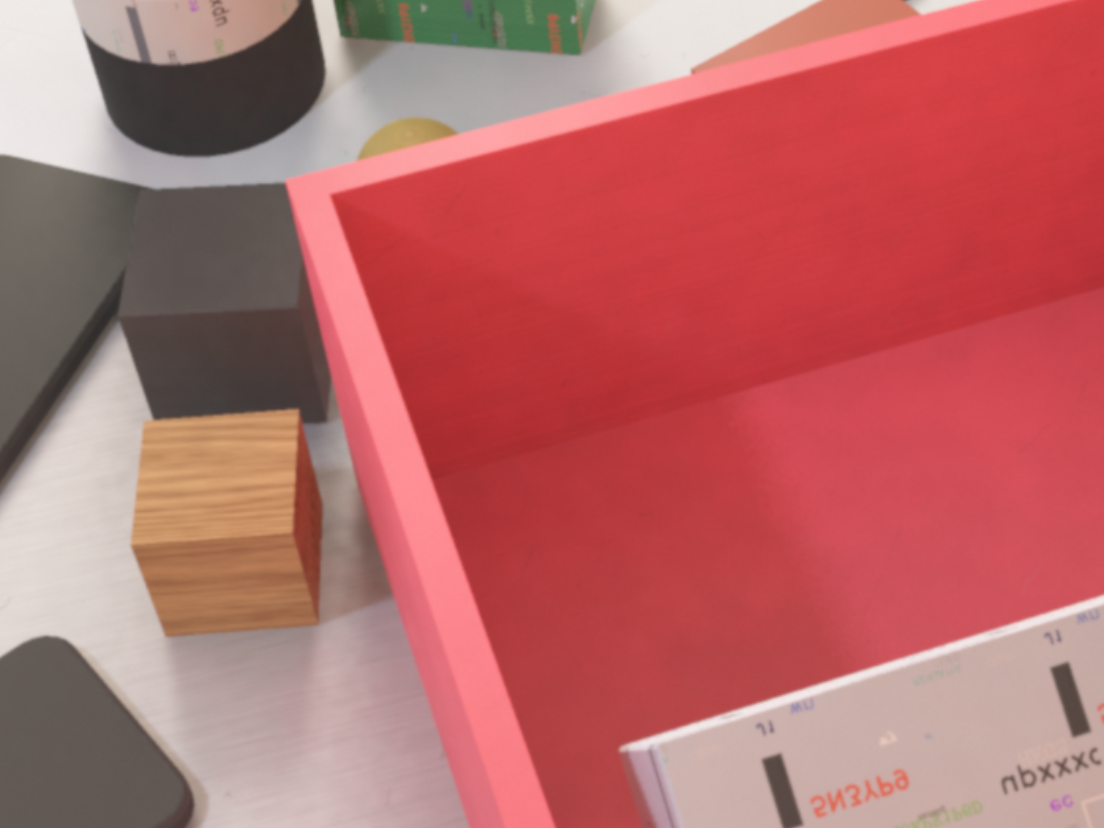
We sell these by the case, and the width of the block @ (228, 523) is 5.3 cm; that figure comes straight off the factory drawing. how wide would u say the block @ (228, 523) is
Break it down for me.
Real span = 5.3 cm (as stated)
There's nothing to calculate: the width is 5.3 cm.
